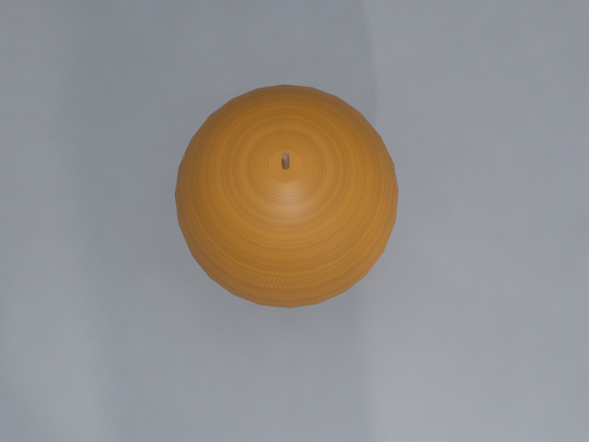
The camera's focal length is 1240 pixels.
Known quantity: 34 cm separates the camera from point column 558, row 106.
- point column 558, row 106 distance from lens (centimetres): 34
